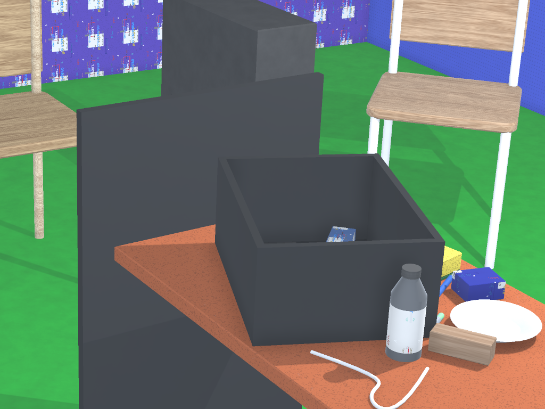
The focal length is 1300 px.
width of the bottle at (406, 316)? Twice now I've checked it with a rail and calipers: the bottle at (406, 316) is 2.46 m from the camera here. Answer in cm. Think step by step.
Depth = 246.0 cm (from the question)
Endpoints: (389, 311), (425, 314)
Apparent size = √((425 - 389)² + (314 - 311)²) = 36 px
True size = depth × apparent size / focal length = 246.0 × 36 / 1300 = 6.8 cm
